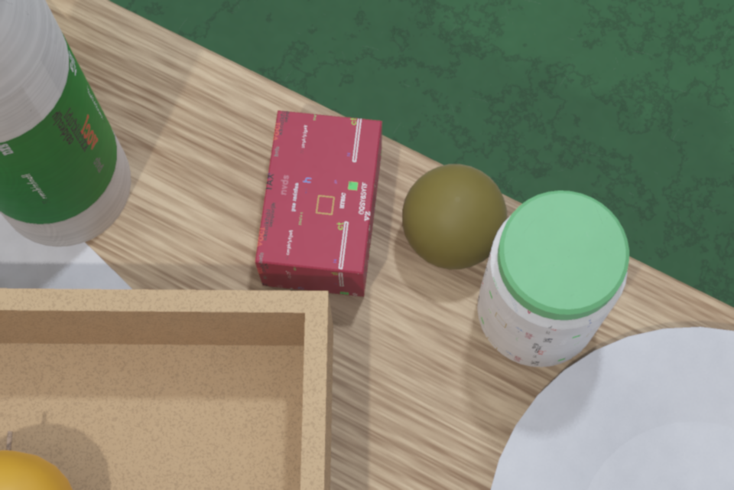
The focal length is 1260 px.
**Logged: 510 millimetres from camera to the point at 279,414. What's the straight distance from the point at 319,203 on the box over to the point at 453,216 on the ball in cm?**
5.4 cm

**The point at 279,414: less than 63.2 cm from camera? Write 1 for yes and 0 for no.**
1

